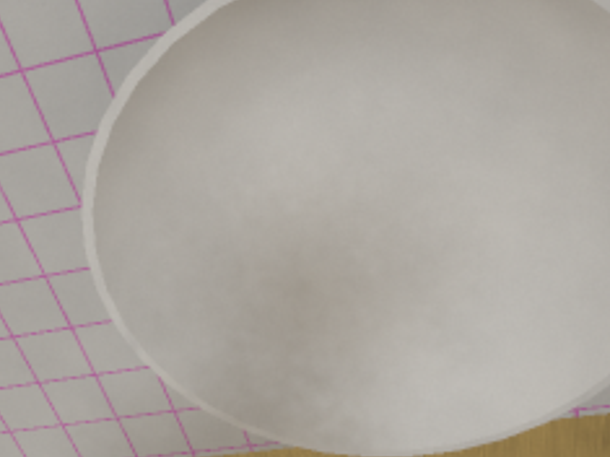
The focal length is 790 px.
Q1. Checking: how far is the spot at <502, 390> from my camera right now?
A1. I'd say 9.9 in.

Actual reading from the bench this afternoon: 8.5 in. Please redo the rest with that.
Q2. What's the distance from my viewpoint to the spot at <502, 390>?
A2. The stated value is 8.5 in.

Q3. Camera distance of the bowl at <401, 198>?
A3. 7.9 in from the camera.

